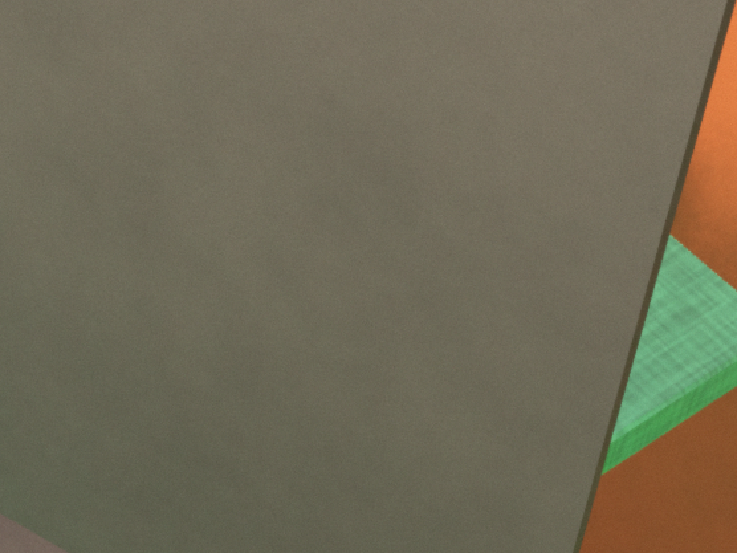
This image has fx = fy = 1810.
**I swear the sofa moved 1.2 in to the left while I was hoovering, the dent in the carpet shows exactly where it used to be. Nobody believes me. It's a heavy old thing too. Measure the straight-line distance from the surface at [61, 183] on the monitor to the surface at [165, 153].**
roughly 1.9 in

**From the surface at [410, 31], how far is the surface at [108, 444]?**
roughly 9.8 in

